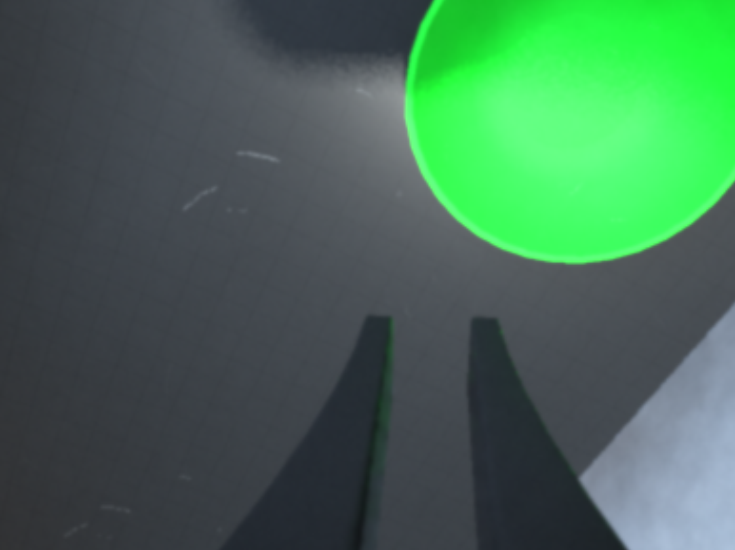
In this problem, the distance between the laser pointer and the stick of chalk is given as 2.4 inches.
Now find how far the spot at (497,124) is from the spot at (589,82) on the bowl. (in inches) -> It comes to 2.1 inches.
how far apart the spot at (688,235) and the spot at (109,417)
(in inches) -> My estimate is 16.5 inches.
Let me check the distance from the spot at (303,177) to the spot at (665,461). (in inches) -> Approximately 30.5 inches.
